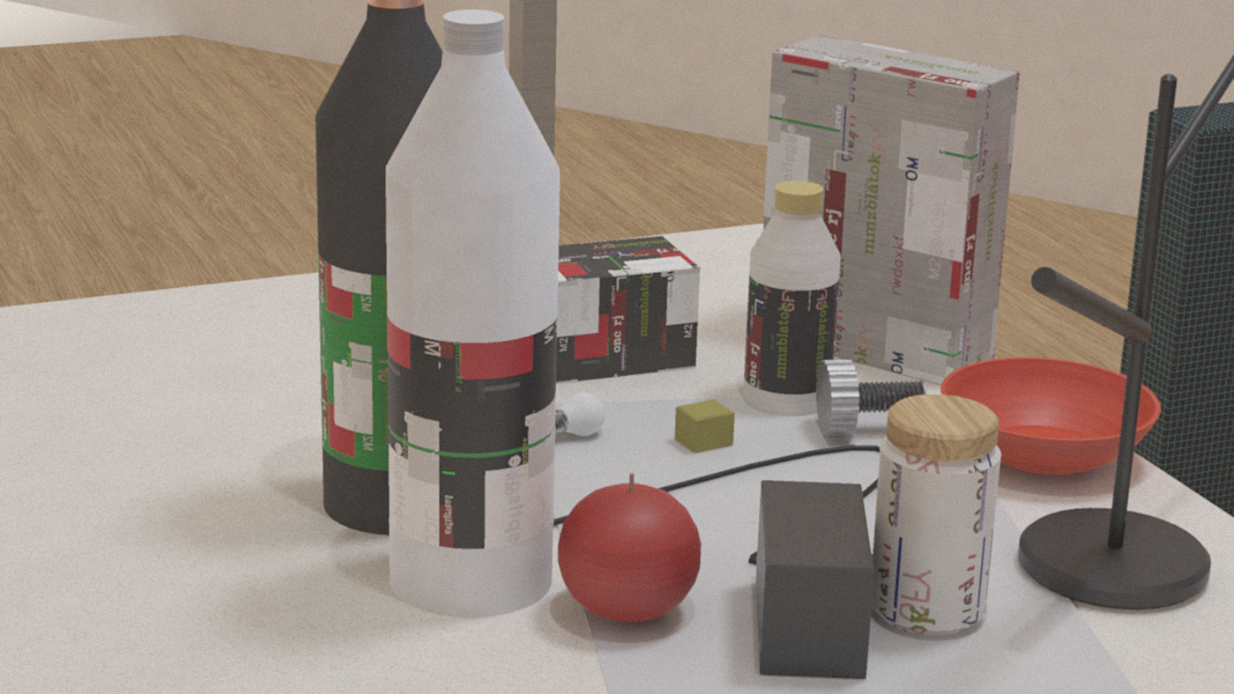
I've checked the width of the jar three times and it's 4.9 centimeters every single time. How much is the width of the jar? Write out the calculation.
True span ≈ 4.9 cm (as stated)
There's nothing to calculate: the width is 4.9 cm.
